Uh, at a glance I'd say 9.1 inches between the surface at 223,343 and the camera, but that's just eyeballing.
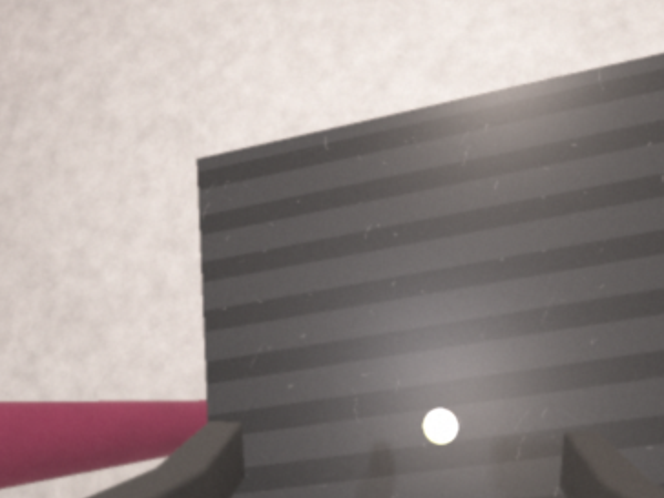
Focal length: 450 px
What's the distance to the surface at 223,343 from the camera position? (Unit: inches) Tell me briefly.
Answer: The camera is separated from the surface at 223,343 by 13.5 inches.
